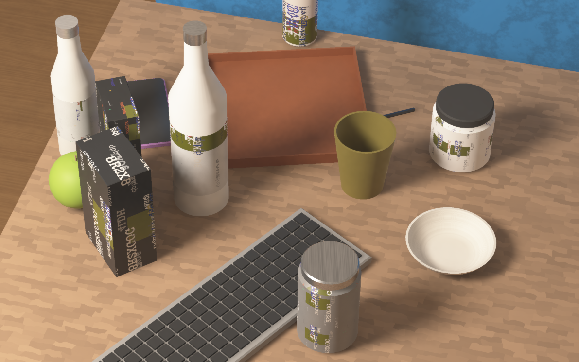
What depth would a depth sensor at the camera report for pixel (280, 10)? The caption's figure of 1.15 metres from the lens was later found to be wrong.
It's roughly 2.78 metres from the lens.
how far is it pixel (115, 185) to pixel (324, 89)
approx 0.48 metres
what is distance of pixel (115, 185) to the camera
The depth is 2.06 metres.
